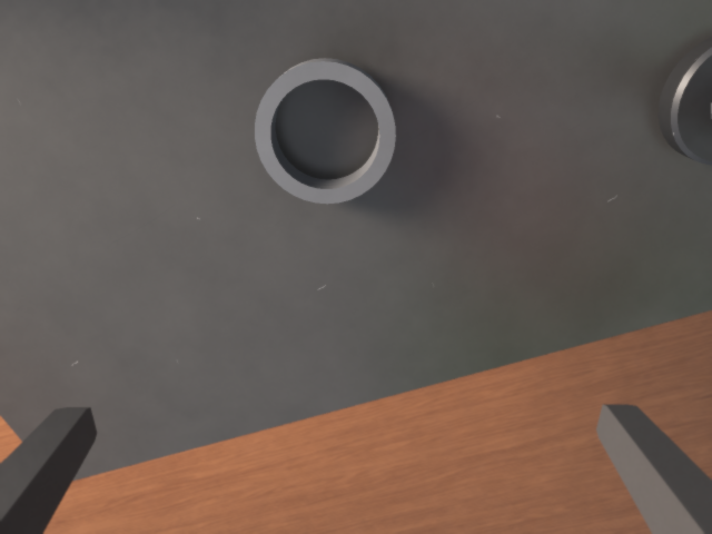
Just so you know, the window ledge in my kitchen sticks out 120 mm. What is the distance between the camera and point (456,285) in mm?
444

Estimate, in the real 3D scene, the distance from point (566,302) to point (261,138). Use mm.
287

